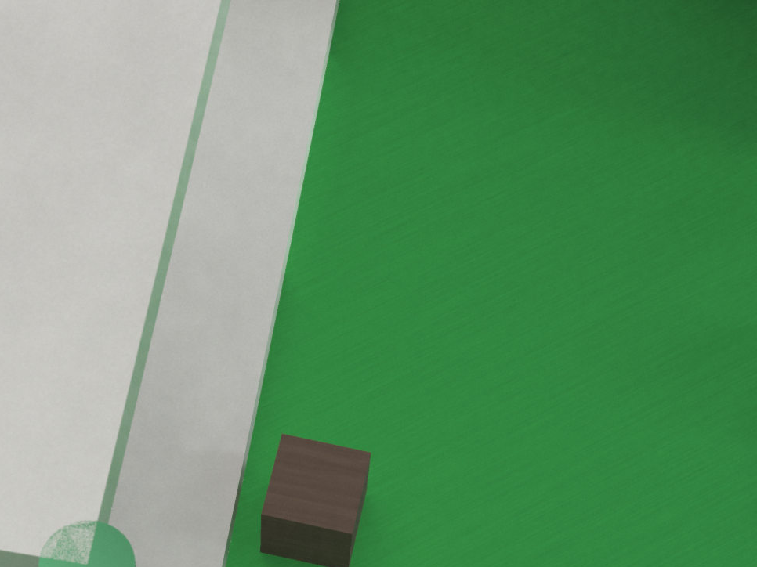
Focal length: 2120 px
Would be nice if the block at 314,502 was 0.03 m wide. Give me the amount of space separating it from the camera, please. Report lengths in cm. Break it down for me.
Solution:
Real span ~ 2.9 cm
Edges: (267, 491), (361, 512)
Apparent span = sqrt((361 - 267)**2 + (512 - 491)**2) = 96 px
Depth = focal length * real span / apparent span = 2120 * 2.9 / 96 = 64.0 cm
